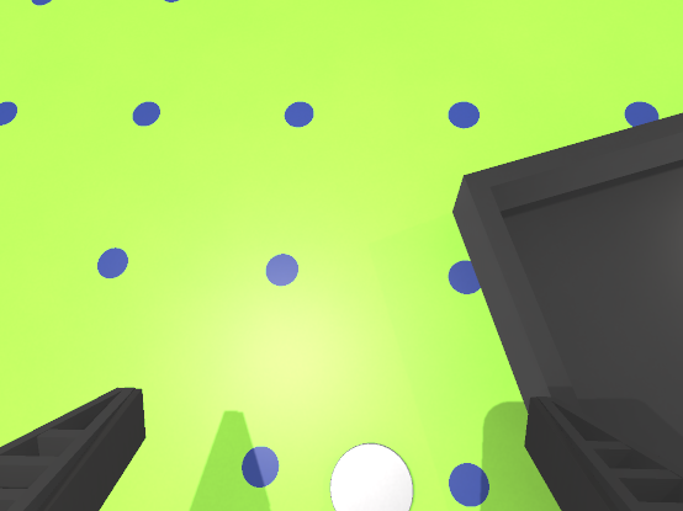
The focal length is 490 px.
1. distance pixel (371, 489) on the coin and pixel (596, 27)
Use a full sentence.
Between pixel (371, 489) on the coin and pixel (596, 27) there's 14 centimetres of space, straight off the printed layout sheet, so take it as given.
A string stretched from pixel (371, 489) on the coin to pixel (596, 27) would measure 14 centimetres.
